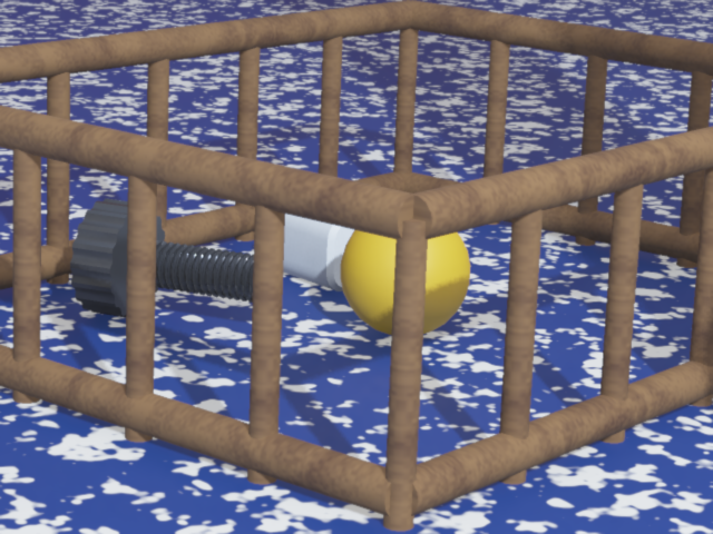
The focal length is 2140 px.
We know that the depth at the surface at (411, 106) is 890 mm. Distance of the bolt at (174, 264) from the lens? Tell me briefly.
701 mm from the camera.

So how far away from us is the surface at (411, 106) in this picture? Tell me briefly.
From what you told me, 890 mm.

